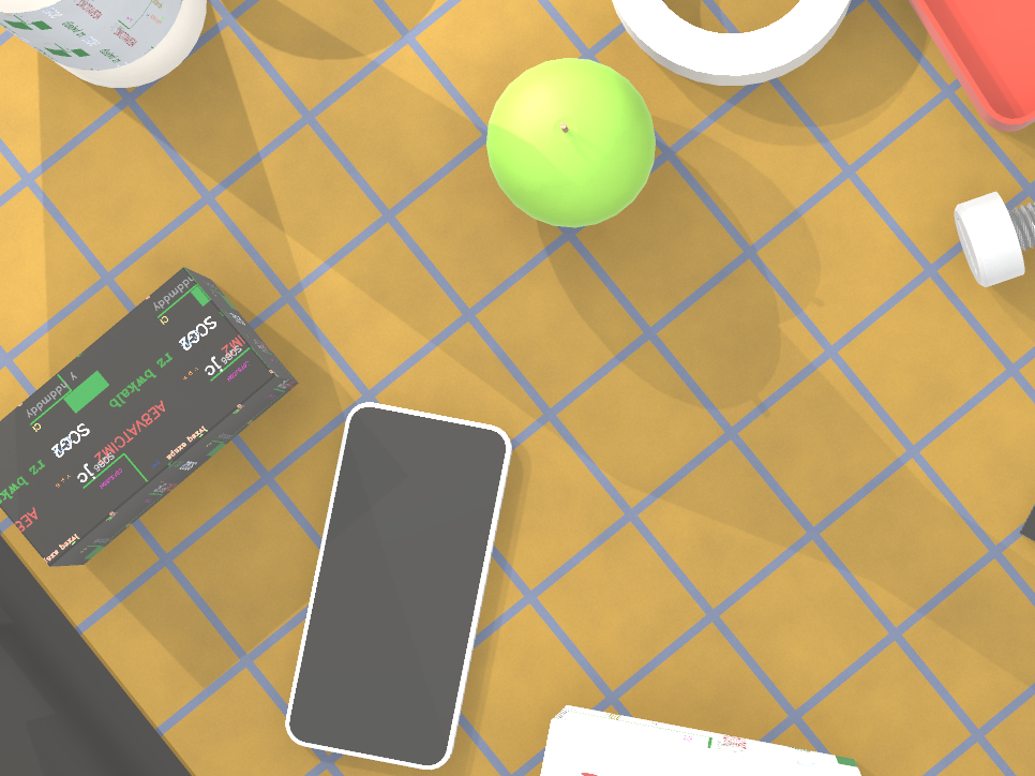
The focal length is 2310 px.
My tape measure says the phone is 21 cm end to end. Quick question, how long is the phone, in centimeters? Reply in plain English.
No need to estimate: it's 21 cm.
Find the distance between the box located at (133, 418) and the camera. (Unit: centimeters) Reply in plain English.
The depth is 134 cm.
